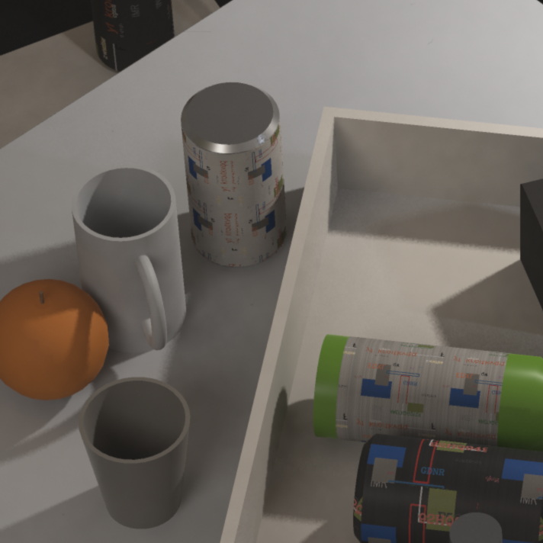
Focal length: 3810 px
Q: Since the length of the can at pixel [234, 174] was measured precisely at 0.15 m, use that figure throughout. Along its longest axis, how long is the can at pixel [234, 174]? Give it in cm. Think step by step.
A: Real size ≈ 15.0 cm (given)
There's nothing to calculate: the length is 15.0 cm.
